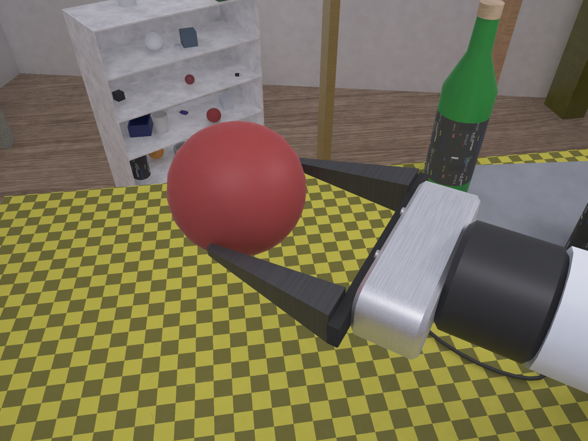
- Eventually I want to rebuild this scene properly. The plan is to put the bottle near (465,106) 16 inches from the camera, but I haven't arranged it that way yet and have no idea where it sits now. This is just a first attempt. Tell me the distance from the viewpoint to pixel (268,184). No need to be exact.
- 10 inches
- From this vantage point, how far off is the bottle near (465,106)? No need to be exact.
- 25 inches
